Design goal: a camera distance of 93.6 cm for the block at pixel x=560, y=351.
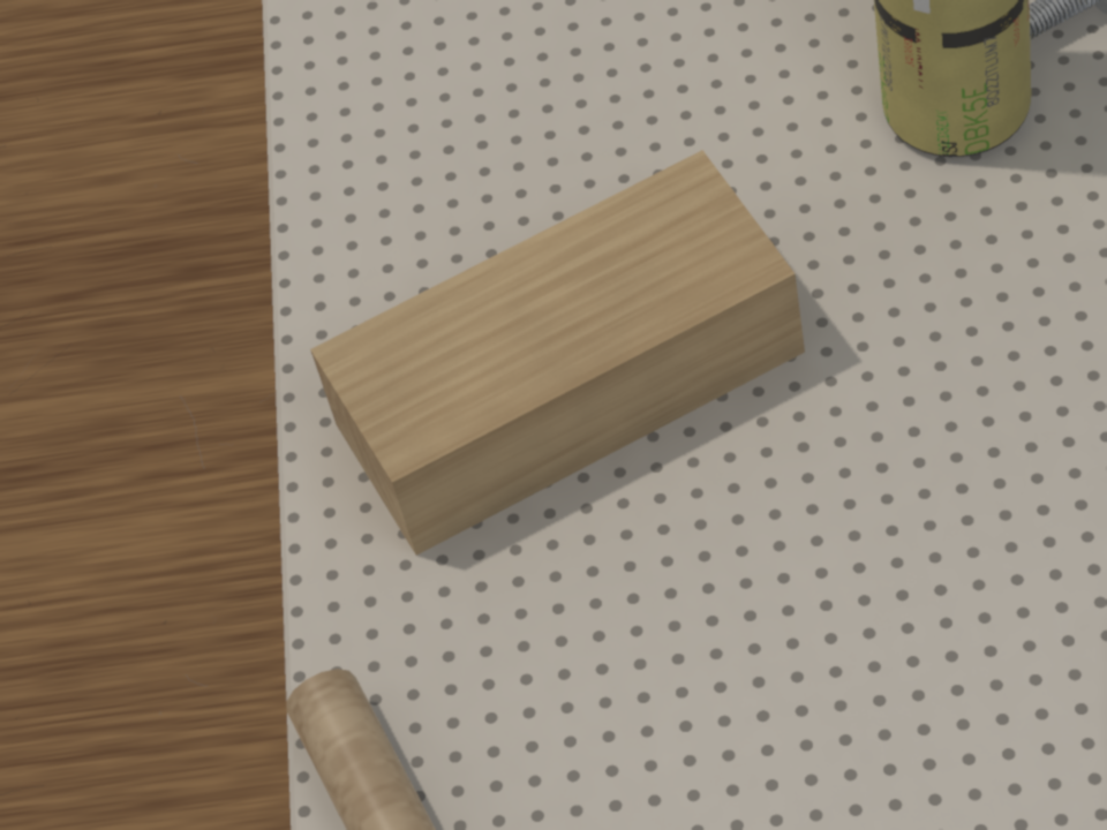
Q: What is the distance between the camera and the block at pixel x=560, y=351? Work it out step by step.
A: Actual size ≈ 7.7 cm
Edge pixels: (511, 246), (617, 448)
Size in the image = √((617 − 511)² + (448 − 246)²) = 228 px
Focal length ≈ 3270 px
Depth = focal length × actual size / size in the image = 3270 × 7.7 / 228 = 110.4 cm
